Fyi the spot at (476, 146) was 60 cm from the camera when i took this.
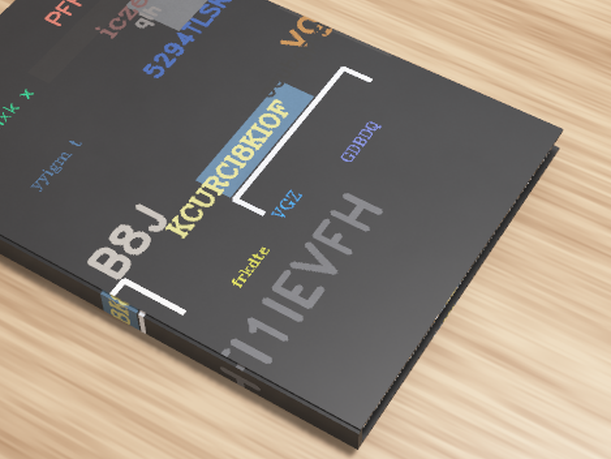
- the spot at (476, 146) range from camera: 60 cm.
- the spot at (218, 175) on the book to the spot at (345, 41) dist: 9 cm.
